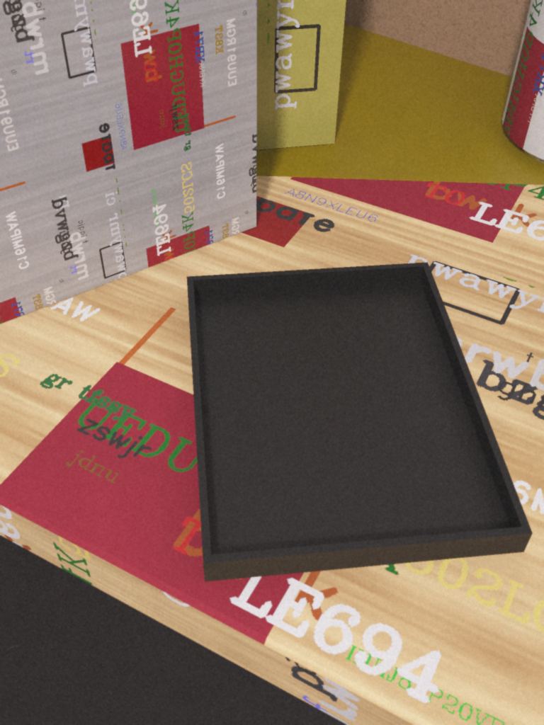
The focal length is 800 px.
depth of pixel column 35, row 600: 40.7 inches
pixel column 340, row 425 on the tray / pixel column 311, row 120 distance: 8 inches
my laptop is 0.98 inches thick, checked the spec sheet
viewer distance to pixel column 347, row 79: 19.7 inches
